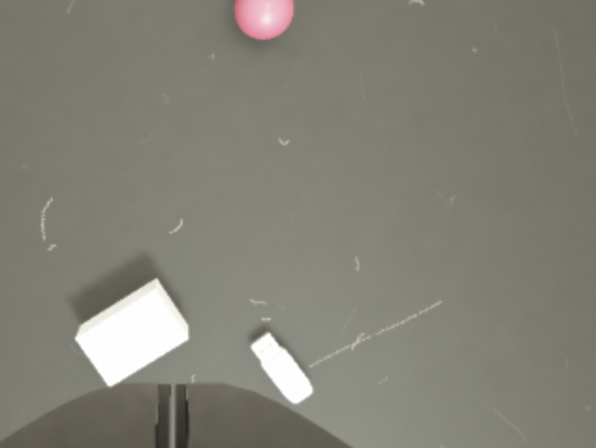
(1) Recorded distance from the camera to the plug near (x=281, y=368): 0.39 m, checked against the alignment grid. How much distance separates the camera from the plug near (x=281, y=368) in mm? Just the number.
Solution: 390
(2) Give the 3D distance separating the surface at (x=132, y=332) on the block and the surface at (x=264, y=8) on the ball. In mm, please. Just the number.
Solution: 171
